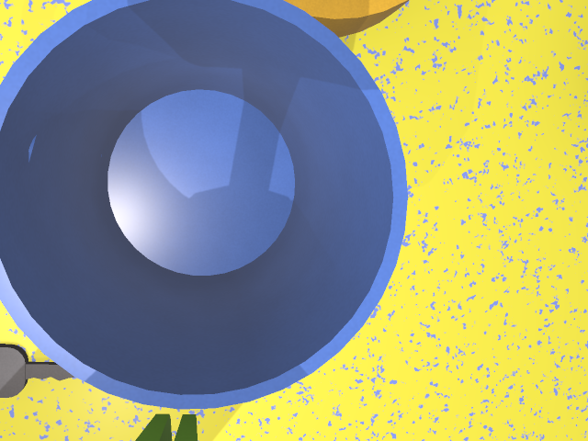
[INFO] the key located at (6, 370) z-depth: 163 millimetres
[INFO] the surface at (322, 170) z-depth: 133 millimetres
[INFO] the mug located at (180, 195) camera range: 168 millimetres
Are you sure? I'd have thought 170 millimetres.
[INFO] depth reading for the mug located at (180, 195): 168 millimetres
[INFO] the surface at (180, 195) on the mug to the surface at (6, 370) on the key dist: 98 millimetres
